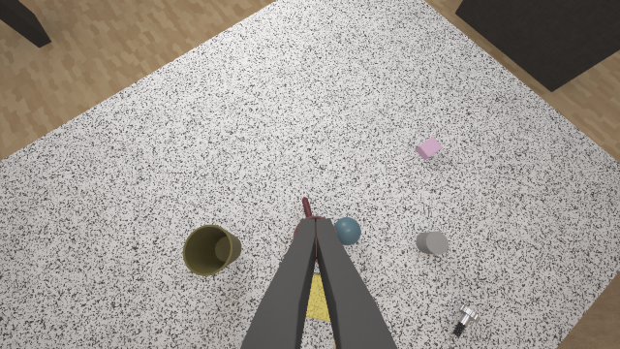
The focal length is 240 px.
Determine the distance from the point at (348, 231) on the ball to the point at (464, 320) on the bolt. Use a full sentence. As the crow flies, the point at (348, 231) on the ball to the point at (464, 320) on the bolt is 0.227 metres.
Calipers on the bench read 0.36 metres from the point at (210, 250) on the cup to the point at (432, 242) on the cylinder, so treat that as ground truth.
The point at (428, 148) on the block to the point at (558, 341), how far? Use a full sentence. The segment joining the point at (428, 148) on the block and the point at (558, 341) has a length of 0.364 metres.
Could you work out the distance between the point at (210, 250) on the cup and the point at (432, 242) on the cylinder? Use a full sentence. The distance from the point at (210, 250) on the cup to the point at (432, 242) on the cylinder is 0.36 metres.
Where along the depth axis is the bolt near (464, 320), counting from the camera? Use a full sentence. Seen from the camera, the bolt near (464, 320) lies at a depth of 0.376 metres.
